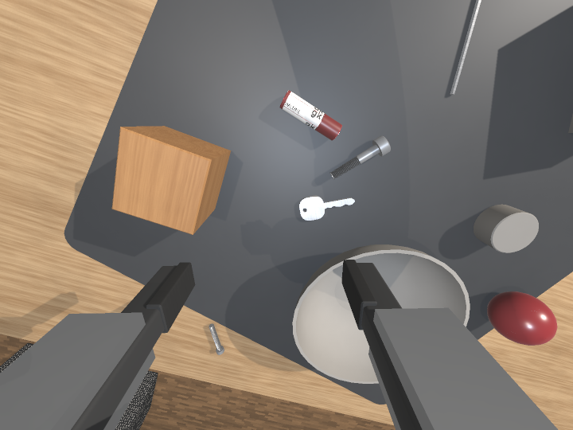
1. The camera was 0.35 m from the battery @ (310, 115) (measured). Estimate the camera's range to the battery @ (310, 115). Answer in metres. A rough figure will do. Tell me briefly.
0.35 m from the camera.
